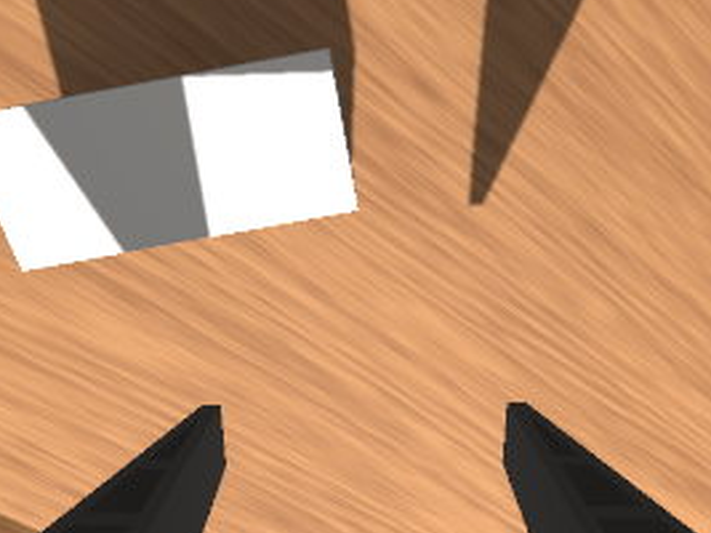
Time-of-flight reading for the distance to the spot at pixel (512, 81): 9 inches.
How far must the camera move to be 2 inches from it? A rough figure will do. That comes to 7 inches.
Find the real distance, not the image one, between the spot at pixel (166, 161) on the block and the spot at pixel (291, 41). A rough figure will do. Straight line: 3 inches.
